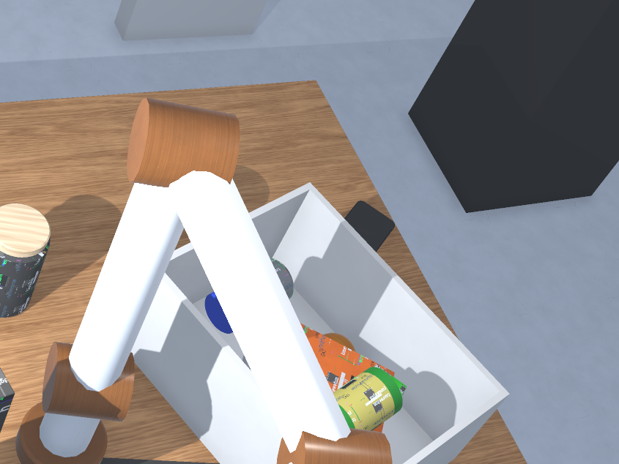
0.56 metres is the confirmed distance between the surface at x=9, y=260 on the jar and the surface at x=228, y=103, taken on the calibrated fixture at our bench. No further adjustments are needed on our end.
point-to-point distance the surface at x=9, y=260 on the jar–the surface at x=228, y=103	0.56 metres
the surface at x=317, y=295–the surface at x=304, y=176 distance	0.24 metres
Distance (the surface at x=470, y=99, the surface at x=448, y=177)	0.21 metres
